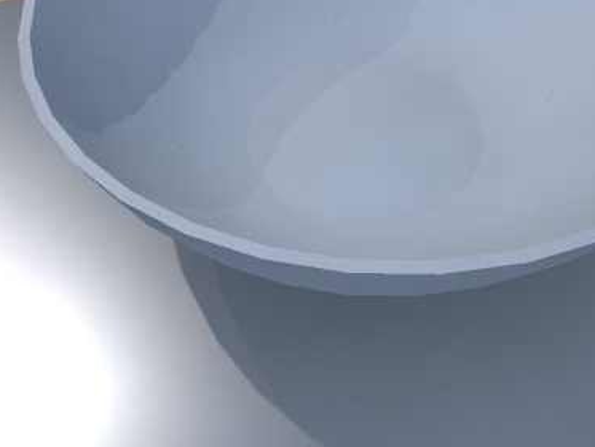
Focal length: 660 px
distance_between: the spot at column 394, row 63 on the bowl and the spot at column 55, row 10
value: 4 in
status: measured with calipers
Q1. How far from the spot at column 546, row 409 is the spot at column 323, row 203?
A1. 3 in

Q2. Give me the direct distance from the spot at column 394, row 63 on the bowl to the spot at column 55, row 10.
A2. 4 in

